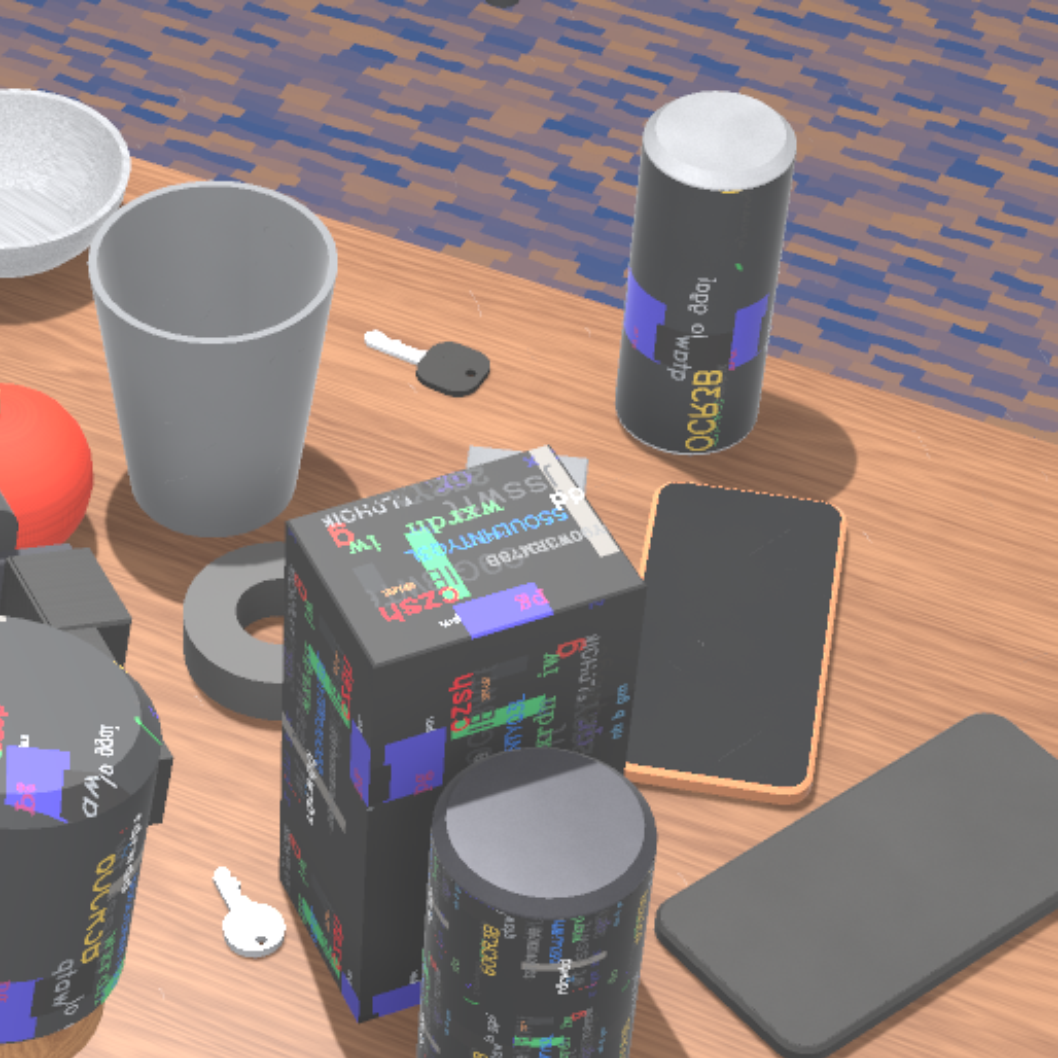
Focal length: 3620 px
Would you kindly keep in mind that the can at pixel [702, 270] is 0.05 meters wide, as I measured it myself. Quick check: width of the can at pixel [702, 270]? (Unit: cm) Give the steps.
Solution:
True size = 5.0 cm, as given
There's nothing to calculate: the width is 5.0 cm.
